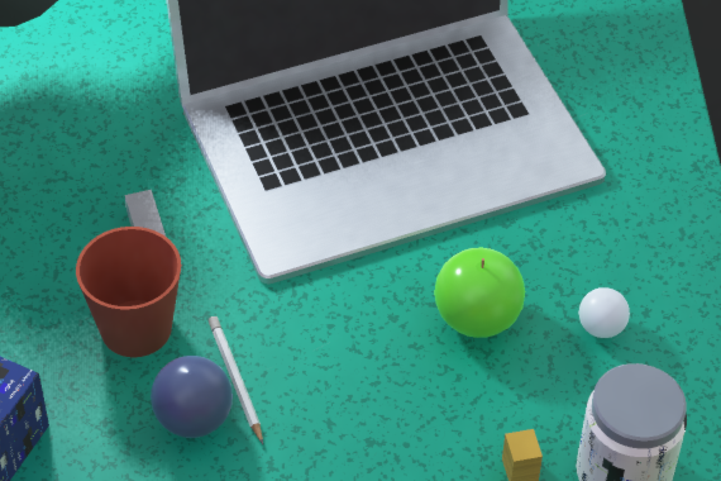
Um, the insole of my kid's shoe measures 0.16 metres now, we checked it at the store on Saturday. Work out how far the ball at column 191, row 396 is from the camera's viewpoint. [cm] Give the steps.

Real span ≈ 6.5 cm
Endpoints: (151, 396), (232, 396)
Apparent span = 232 - 151 = 81 px
Focal length ≈ 1910 px
Depth = focal length * real span / apparent span = 1910 * 6.5 / 81 = 153.3 cm
